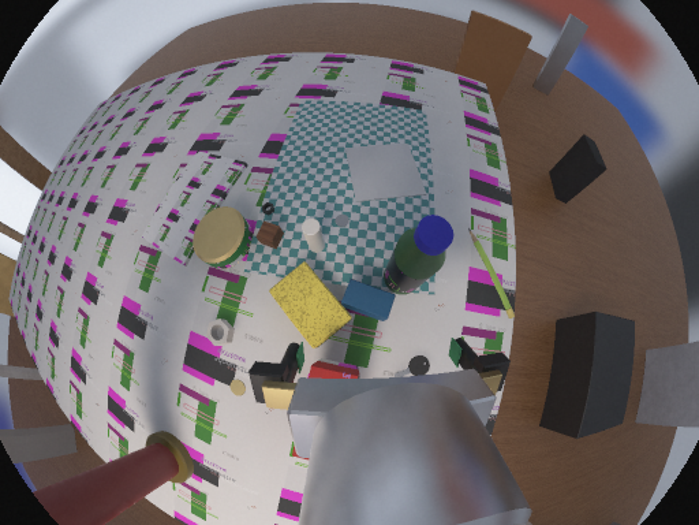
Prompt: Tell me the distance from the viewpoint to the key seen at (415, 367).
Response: 27.3 centimeters

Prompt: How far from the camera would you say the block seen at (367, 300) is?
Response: 26.2 centimeters

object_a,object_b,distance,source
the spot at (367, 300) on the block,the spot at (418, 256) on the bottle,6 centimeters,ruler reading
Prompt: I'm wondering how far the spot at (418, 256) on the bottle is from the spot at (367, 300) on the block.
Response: 6 centimeters

